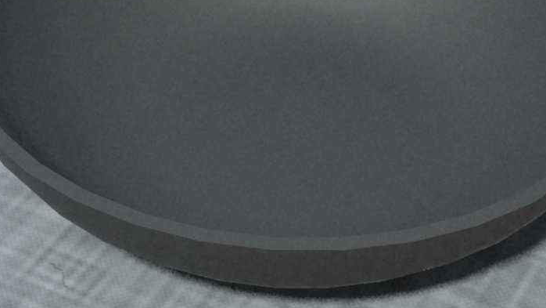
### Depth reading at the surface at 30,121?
About 298 mm.

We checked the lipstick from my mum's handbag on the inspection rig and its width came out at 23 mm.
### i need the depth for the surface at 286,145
Estimated at 311 mm.

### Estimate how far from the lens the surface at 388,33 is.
338 mm or so.

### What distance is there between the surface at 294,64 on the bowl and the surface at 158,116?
approx 33 mm

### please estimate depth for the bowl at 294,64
Depth: 332 mm.

